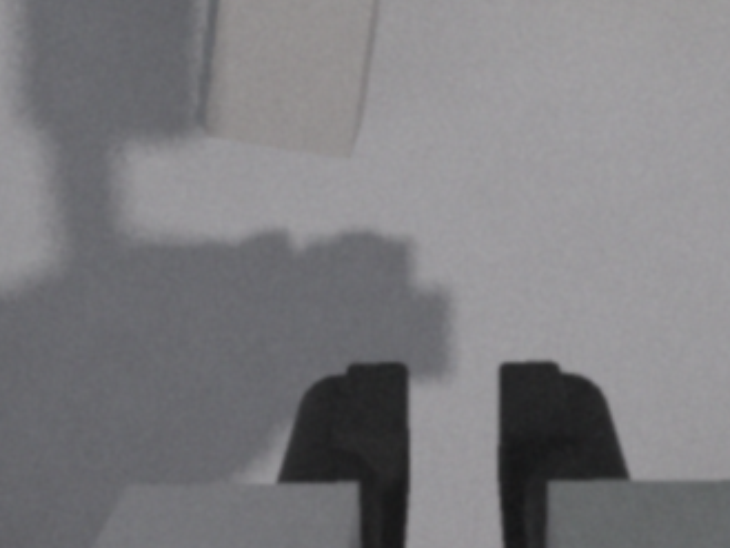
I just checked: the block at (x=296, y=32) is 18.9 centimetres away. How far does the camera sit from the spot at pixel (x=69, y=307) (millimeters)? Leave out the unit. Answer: 245
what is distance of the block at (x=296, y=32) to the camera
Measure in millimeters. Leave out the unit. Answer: 189
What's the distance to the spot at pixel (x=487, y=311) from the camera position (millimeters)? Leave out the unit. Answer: 239
